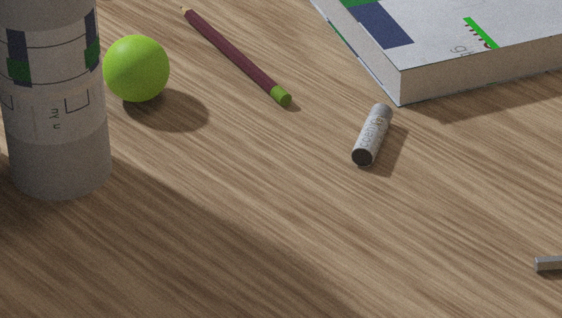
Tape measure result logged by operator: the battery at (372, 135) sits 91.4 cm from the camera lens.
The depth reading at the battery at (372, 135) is 91.4 cm.
